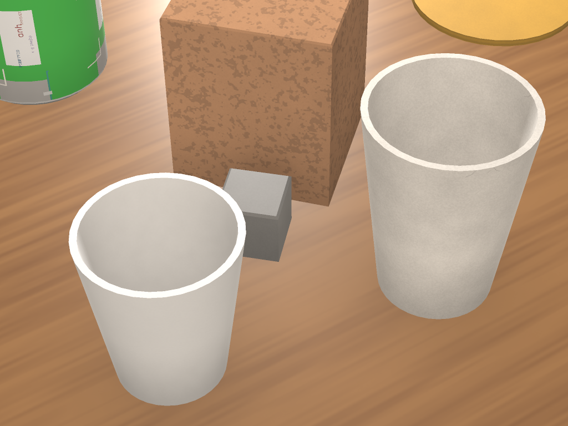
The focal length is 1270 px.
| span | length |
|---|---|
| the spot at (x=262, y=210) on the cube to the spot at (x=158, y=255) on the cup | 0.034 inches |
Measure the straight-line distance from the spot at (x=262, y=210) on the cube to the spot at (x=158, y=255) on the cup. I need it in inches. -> About 2.2 inches, going by the photo. Is 0.034 inches a typo?
